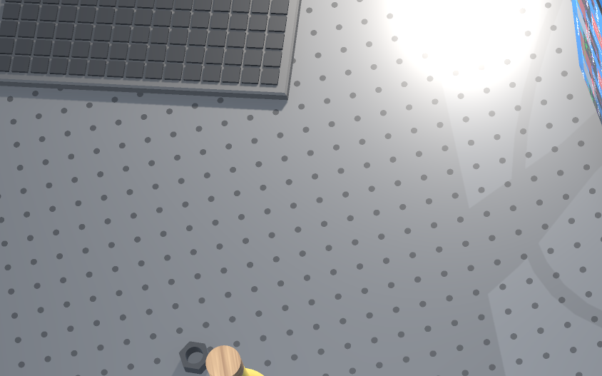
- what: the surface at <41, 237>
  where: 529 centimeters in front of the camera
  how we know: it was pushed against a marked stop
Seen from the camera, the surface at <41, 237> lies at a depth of 529 centimeters.
